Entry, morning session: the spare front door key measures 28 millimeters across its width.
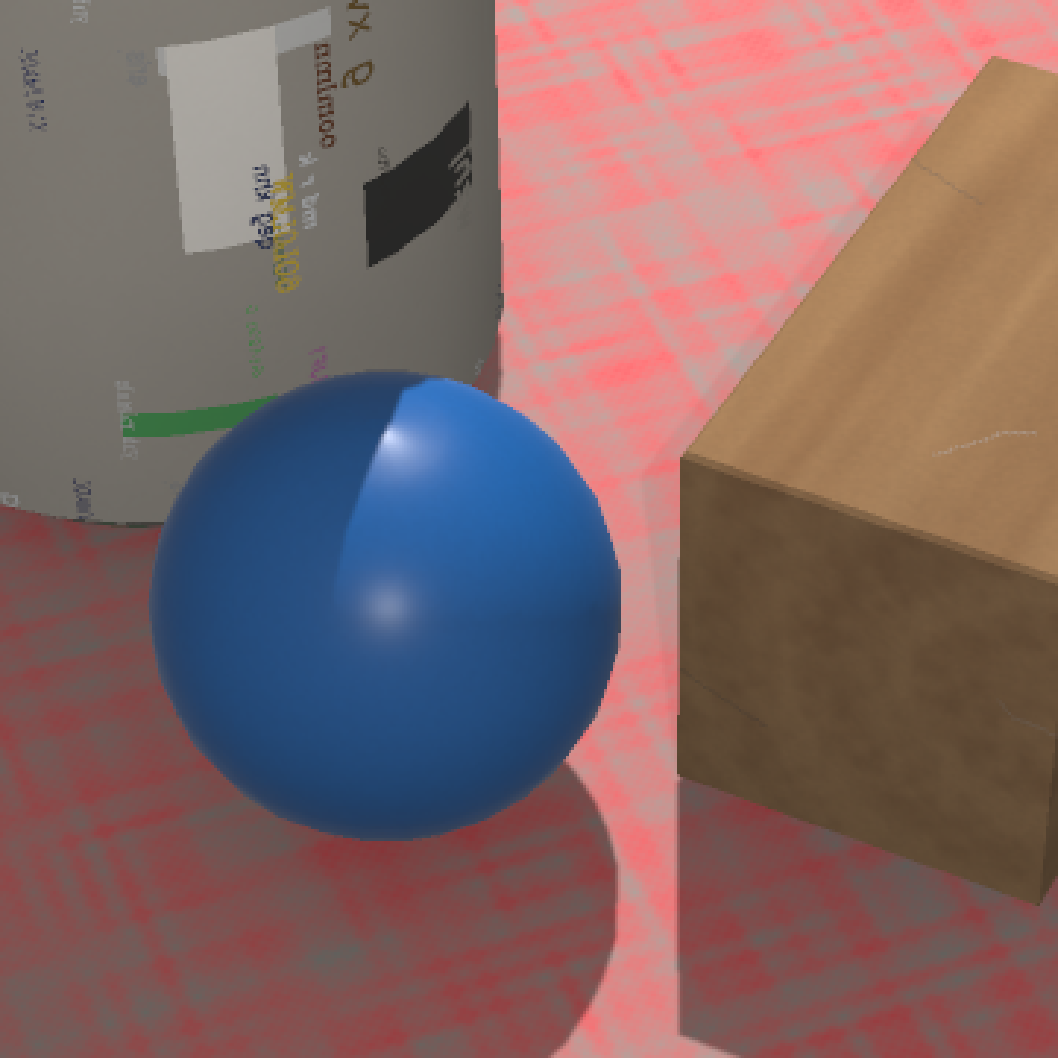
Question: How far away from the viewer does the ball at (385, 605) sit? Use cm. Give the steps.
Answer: Actual size ≈ 4.1 cm
Opposite edges: (150, 606), (619, 606)
Apparent size = 619 − 150 = 469 px
Focal length ≈ 4100 px
Distance = focal length × actual size ÷ apparent size = 4100 × 4.1 ÷ 469 = 35.8 cm
